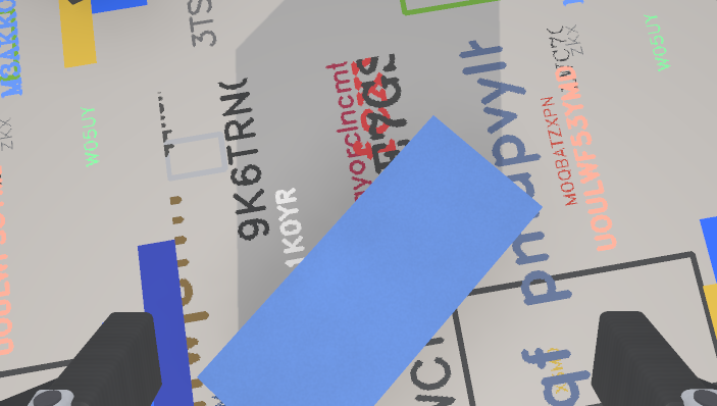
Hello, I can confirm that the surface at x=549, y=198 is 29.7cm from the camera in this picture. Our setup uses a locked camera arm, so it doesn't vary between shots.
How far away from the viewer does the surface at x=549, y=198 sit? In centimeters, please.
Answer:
29.7
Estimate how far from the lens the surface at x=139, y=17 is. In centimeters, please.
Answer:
31.7
